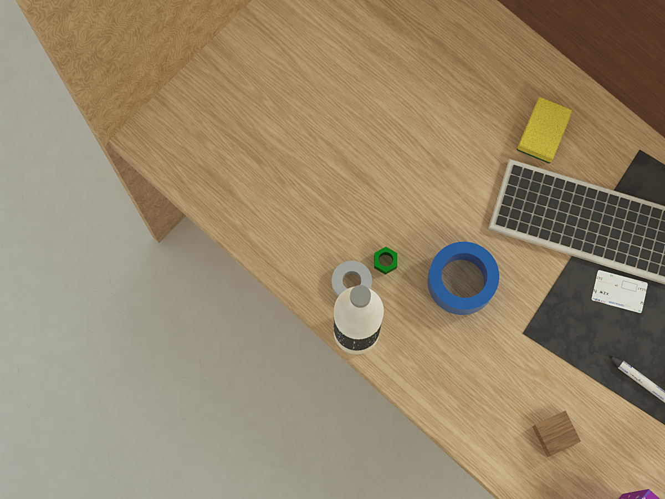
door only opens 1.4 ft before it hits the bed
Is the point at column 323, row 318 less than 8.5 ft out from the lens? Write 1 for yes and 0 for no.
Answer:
1
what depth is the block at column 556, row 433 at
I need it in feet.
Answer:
The block at column 556, row 433 sits 6.3 ft from the camera.
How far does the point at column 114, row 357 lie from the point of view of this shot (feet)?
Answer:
The z-distance from the camera to the point at column 114, row 357 is 8.8 ft.
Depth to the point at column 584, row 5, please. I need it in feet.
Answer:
Relative to the camera, the point at column 584, row 5 sits at a depth of 8.1 ft.
